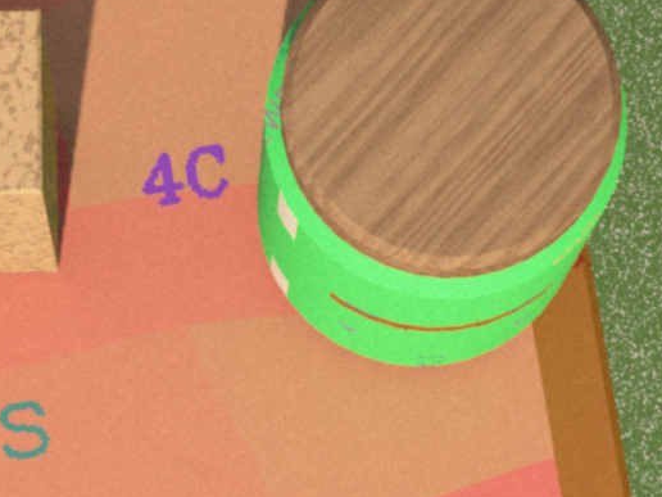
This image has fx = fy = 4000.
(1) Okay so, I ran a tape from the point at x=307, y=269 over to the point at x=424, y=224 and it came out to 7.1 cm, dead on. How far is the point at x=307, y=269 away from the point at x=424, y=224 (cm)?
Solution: 7.1 cm
